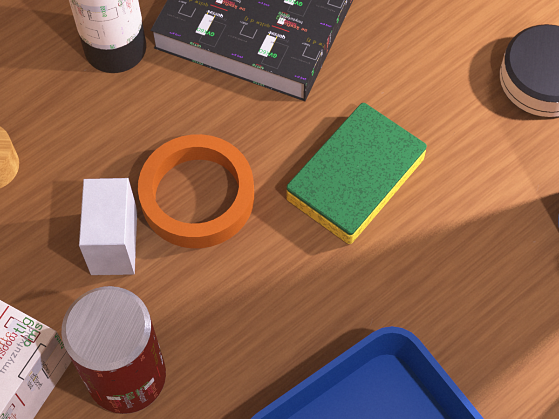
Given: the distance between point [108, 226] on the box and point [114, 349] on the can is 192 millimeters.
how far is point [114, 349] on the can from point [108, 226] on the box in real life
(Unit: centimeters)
According to the information above, 19.2 centimetres.
